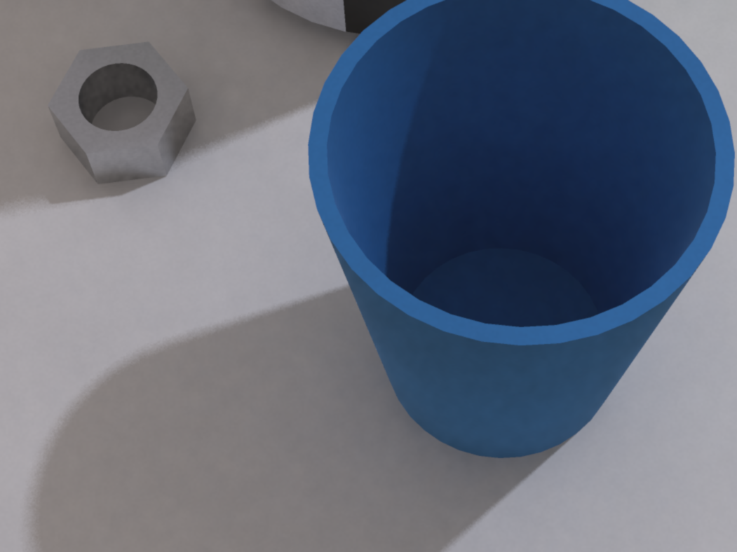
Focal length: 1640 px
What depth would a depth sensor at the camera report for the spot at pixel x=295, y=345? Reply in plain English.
Relative to the camera, the spot at pixel x=295, y=345 sits at a depth of 336 mm.
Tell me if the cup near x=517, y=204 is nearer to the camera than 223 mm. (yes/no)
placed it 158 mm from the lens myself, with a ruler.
Yes
